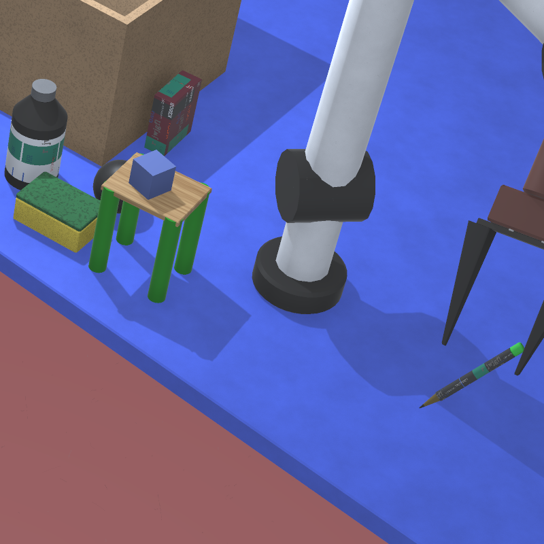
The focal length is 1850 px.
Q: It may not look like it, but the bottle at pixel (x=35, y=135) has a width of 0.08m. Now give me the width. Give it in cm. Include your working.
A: Actual span = 8.0 cm (your figure)
There's nothing to calculate: the width is 8.0 cm.
